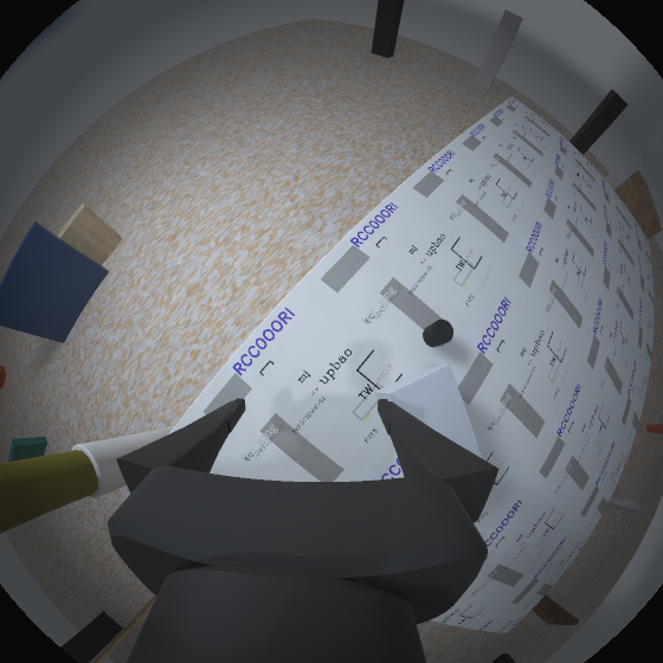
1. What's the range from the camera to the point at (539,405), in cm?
It's roughly 28.6 cm from the lens.
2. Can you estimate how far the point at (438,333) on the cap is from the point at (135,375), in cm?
Just about 129 cm.
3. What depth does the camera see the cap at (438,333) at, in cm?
27.4 cm.
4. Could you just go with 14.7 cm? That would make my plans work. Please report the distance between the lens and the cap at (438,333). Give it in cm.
The depth is 27.4 cm.
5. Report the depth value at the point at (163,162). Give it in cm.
126.5 cm, roughly.
